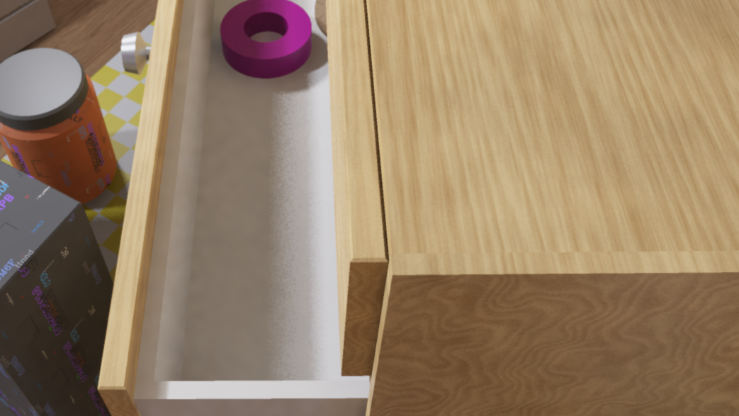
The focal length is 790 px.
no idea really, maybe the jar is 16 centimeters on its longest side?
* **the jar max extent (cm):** 12.4
